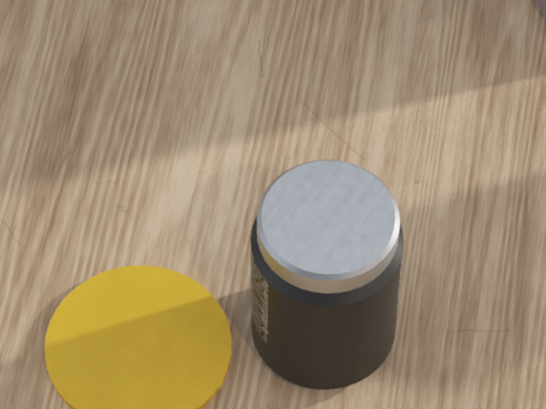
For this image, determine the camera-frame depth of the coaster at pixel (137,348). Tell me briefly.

Close to 1157 mm.

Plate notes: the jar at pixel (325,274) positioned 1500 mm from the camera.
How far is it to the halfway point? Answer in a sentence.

That comes to 750 mm.

